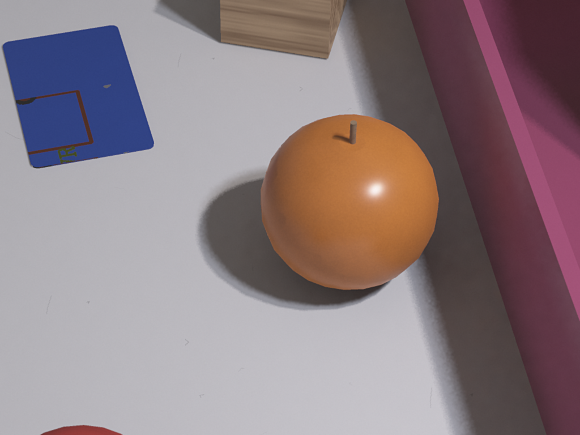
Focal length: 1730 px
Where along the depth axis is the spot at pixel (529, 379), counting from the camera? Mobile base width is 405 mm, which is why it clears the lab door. ~663 mm
